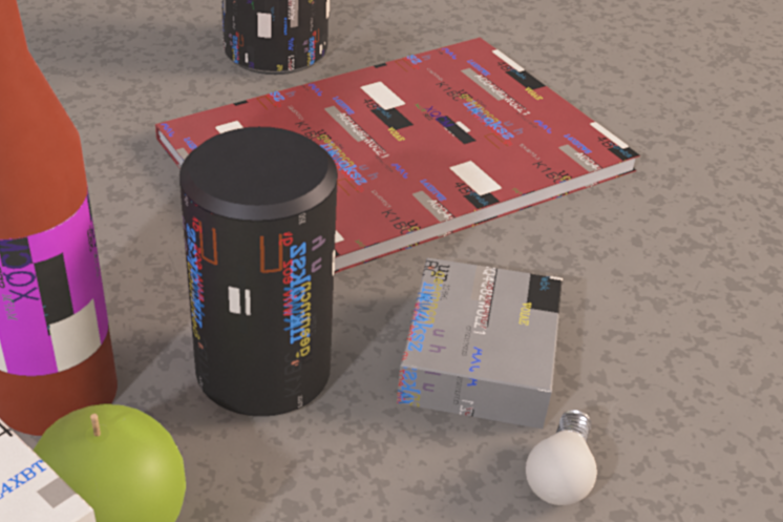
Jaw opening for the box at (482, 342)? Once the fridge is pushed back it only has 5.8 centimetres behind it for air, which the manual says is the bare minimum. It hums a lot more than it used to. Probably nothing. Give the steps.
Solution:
Distance from the camera ≈ 50.5 cm
Edge pixels: (410, 328), (554, 354)
Apparent span = √((554 − 410)² + (354 − 328)²) = 146 px
Focal length ≈ 1070 px
True span = distance from the camera × apparent span ÷ focal length = 50.5 × 146 ÷ 1070 = 6.9 cm
